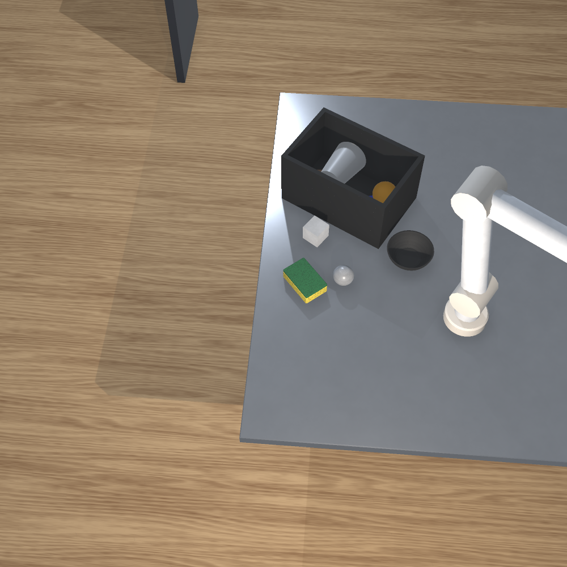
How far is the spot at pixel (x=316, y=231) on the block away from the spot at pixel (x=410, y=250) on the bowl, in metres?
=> ~0.25 meters.
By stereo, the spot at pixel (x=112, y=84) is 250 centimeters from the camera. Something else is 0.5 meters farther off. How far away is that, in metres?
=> 3 meters.
